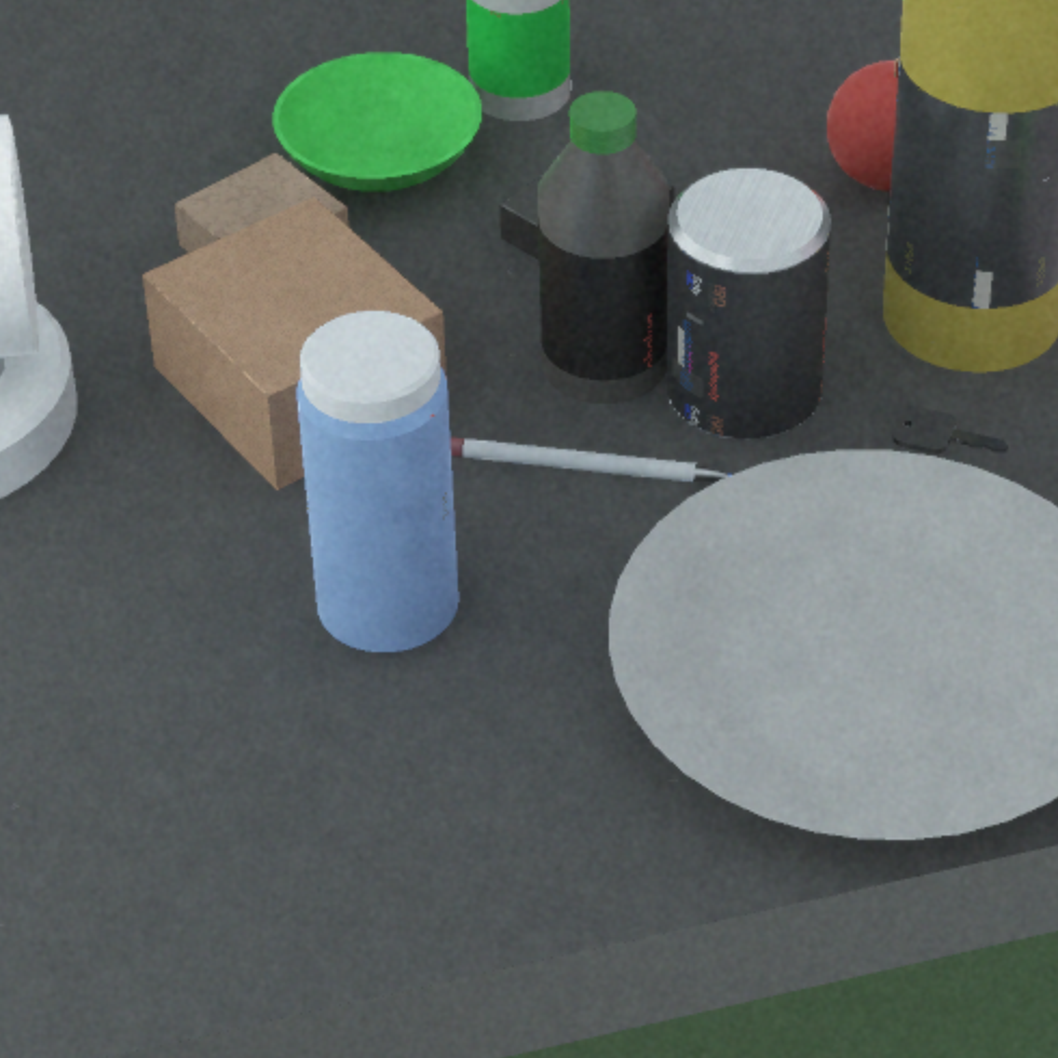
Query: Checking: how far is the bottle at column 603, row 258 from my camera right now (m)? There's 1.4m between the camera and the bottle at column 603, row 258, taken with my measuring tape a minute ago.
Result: That's 1.4m.
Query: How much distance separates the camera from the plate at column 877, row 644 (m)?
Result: It's 1.3m away.
